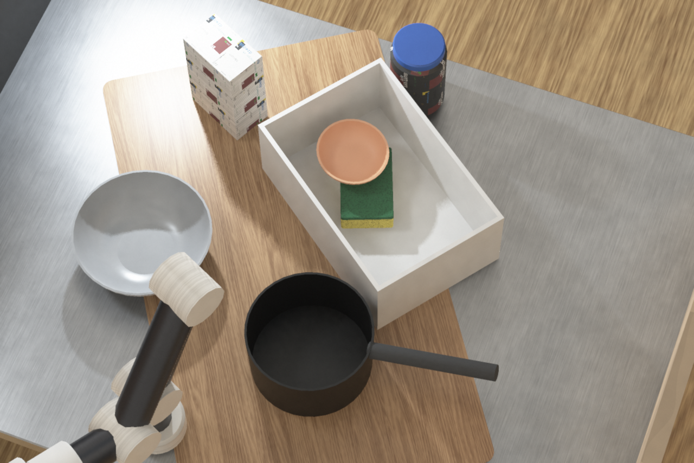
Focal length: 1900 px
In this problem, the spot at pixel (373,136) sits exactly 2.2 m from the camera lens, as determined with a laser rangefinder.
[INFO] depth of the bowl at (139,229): 2.2 m
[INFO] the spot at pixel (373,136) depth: 2.2 m
